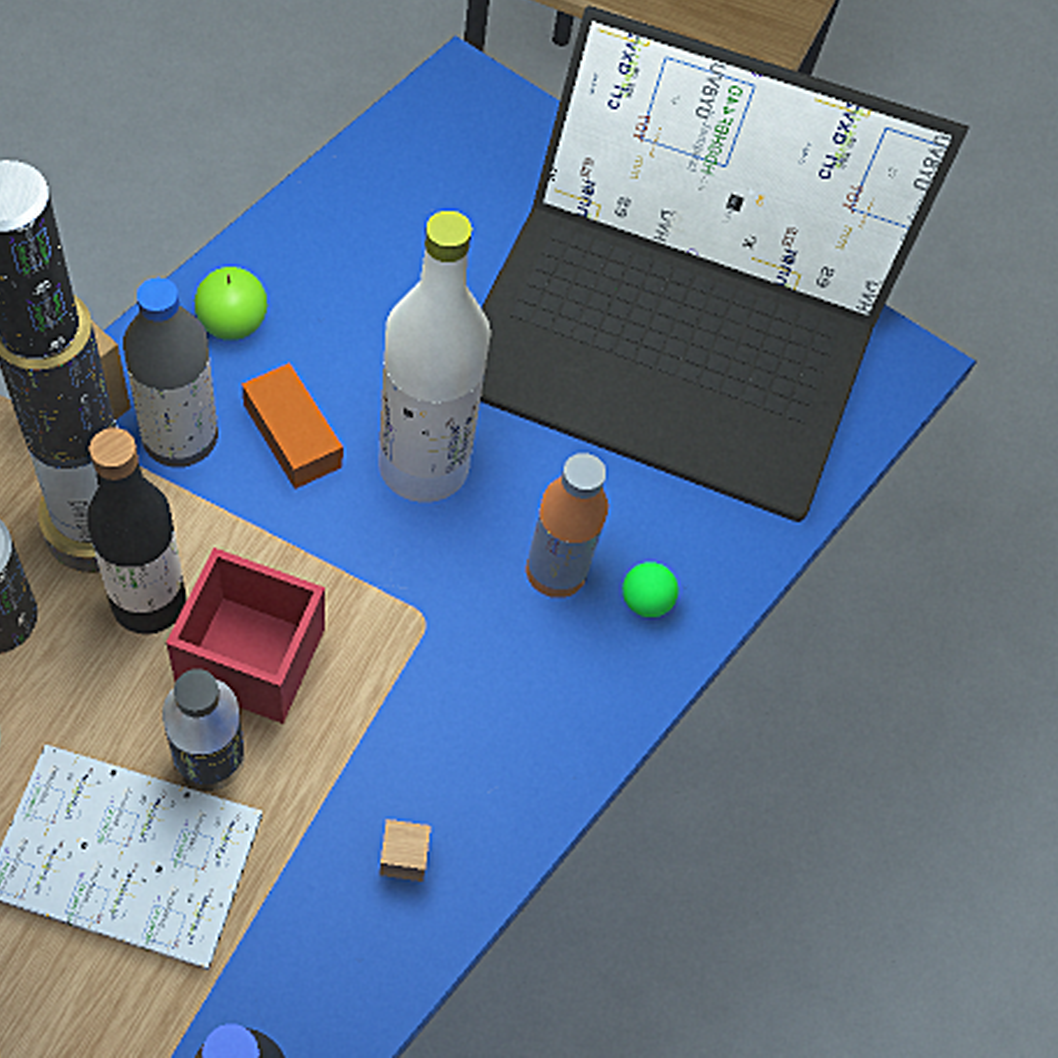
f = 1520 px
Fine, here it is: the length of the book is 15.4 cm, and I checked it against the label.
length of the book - 15.4 cm
